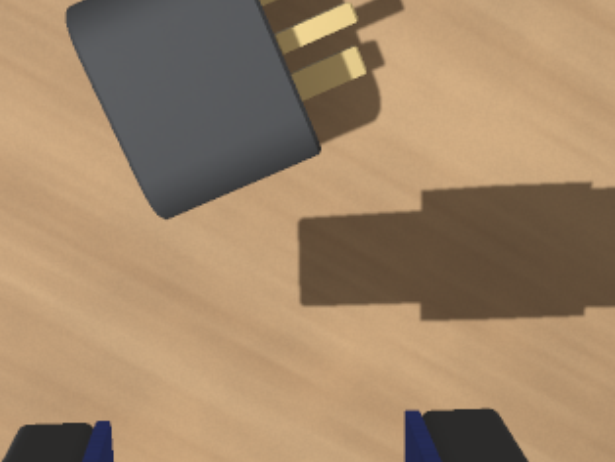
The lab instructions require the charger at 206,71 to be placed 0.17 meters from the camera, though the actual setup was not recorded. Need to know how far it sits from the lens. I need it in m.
0.147 meters

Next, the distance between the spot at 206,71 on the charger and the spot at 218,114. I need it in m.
0.008 meters

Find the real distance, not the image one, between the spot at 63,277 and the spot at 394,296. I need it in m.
0.082 meters

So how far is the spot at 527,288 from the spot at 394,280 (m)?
0.033 meters

